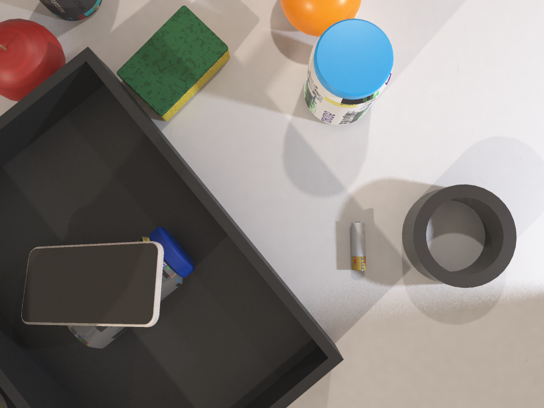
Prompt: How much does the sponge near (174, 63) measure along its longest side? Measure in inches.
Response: 3.9 inches

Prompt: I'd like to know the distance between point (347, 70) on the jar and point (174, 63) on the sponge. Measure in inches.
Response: 7.5 inches

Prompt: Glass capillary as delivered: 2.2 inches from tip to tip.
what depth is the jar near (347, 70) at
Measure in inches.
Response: 19.3 inches

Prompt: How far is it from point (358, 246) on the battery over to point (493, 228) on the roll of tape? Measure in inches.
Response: 5.4 inches

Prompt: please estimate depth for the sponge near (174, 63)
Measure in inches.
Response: 22.8 inches

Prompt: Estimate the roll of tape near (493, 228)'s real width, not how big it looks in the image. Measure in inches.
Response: 4.3 inches

